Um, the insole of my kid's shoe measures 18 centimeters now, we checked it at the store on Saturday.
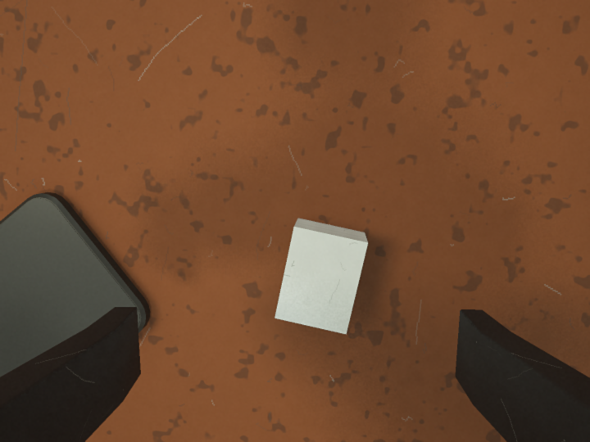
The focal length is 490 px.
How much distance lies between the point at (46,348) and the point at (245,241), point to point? 10 centimeters
